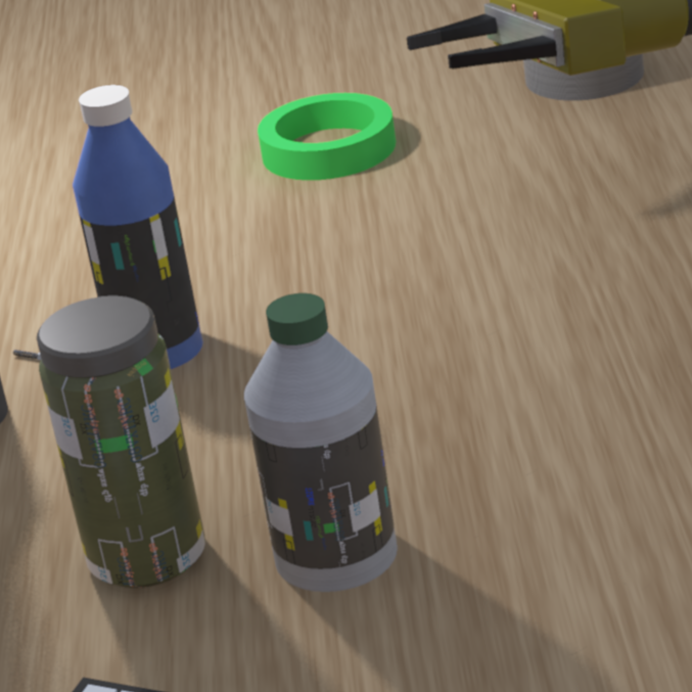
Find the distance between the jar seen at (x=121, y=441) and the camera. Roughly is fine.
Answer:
Approximately 102 cm.
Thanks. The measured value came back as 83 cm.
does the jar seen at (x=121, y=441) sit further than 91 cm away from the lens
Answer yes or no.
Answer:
No.
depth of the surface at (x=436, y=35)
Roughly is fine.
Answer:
Approximately 109 cm.
